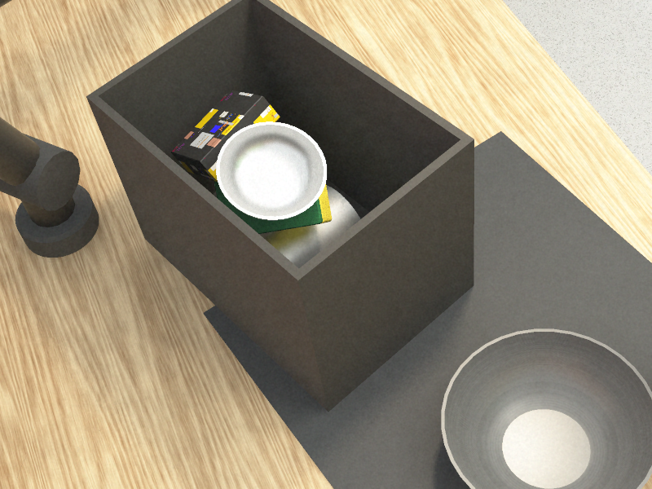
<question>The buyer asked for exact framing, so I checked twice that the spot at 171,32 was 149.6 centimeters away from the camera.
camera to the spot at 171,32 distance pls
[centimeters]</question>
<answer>149.6 centimeters</answer>
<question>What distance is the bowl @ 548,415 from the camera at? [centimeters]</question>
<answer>107.1 centimeters</answer>
